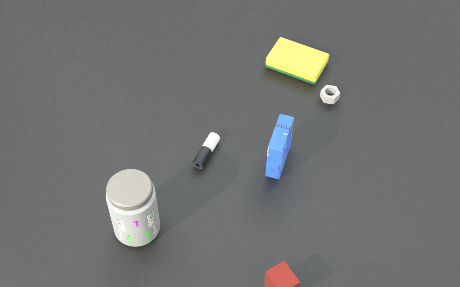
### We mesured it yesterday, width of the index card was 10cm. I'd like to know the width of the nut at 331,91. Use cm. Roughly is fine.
4cm

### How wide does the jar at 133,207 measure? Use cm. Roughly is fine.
7cm

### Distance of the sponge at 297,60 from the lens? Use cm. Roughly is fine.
132cm

